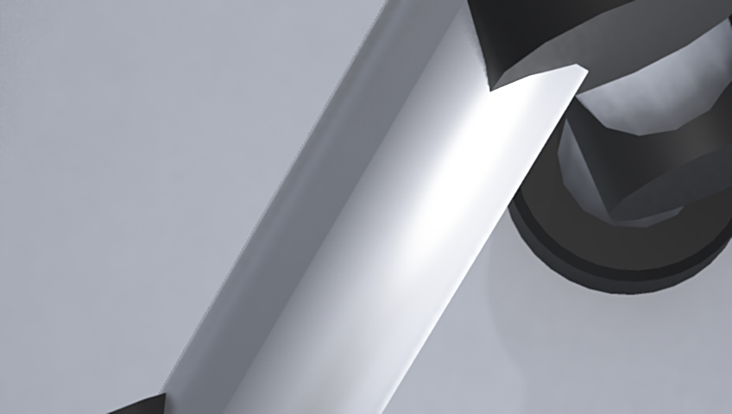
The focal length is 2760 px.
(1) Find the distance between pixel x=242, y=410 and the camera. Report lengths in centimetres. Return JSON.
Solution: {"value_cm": 81.7}
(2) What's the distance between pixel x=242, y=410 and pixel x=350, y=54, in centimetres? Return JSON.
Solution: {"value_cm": 41.1}
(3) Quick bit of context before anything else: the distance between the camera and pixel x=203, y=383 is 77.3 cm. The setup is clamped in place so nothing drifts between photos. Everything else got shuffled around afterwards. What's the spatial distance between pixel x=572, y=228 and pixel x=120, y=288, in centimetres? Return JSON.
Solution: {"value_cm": 18.3}
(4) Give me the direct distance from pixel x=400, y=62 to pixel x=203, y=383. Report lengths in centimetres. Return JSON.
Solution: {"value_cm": 10.8}
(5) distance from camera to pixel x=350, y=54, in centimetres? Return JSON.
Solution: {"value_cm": 113.3}
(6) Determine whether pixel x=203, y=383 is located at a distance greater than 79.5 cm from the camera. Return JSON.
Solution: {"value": false}
